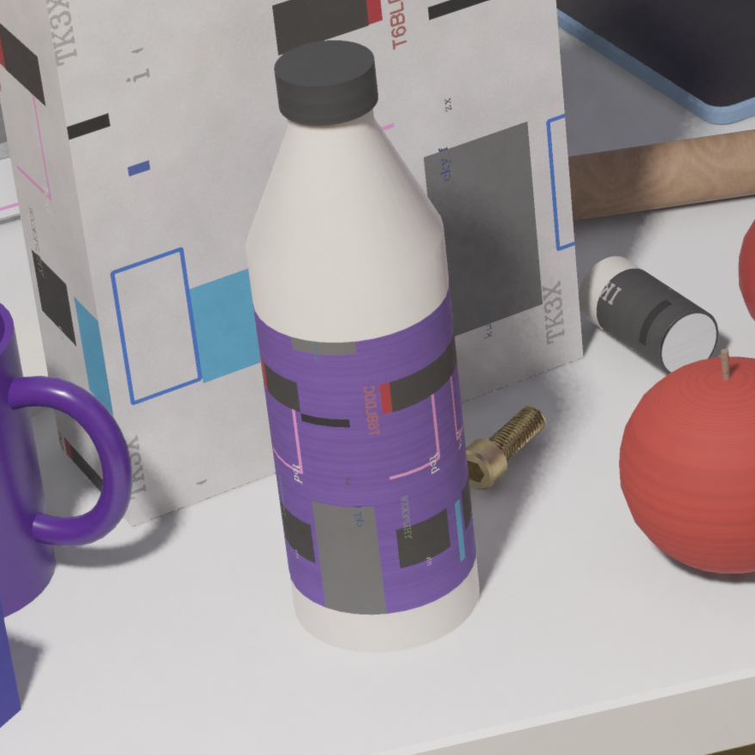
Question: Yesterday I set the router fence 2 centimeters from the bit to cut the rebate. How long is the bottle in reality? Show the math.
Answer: Depth: about 105.9 cm
Opposite edges: (320, 41), (396, 651)
Size in pixels = sqrt((396 - 320)^2 + (651 - 41)^2) = 615 px
Focal length: about 3420 px
Actual size = depth * size in pixels / focal length = 105.9 * 615 / 3420 = 19.0 cm
